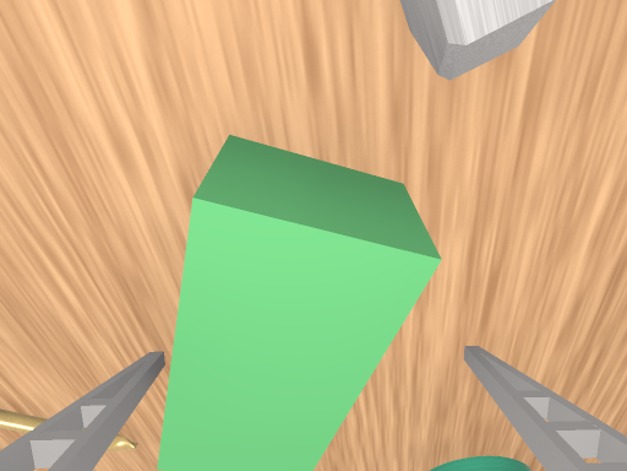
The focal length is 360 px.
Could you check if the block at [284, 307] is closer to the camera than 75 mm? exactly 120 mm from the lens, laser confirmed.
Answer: no
